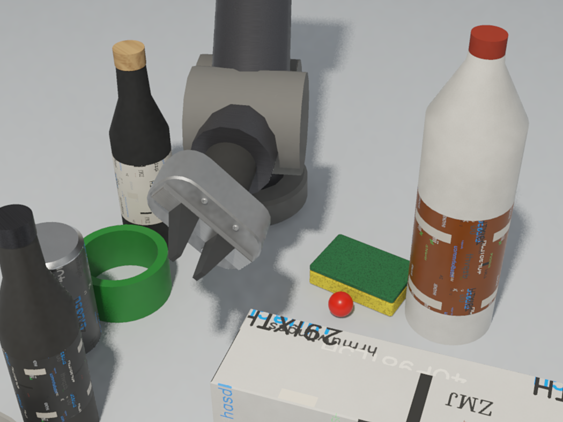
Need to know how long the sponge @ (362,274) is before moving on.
3.9 in
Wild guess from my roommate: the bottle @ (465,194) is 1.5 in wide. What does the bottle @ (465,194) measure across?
3.3 in
